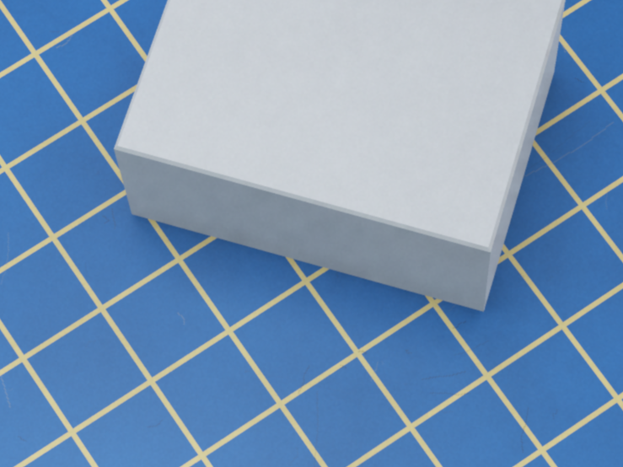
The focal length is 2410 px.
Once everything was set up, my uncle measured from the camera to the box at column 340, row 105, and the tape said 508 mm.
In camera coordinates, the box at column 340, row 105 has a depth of 508 mm.
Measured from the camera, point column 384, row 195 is 501 mm away.
